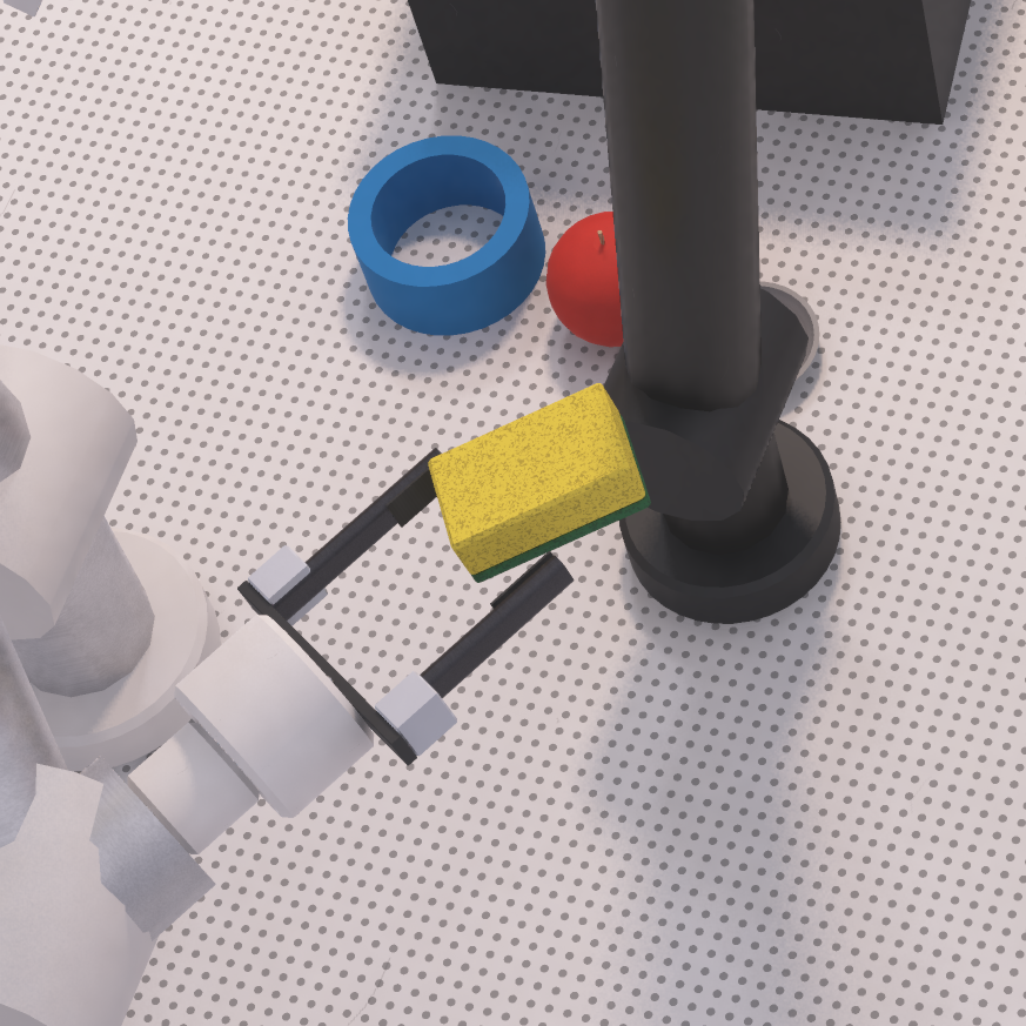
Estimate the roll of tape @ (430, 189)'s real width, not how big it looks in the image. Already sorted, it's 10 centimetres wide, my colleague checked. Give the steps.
True span = 10.0 cm, as given
There's nothing to calculate: the width is 10.0 cm.
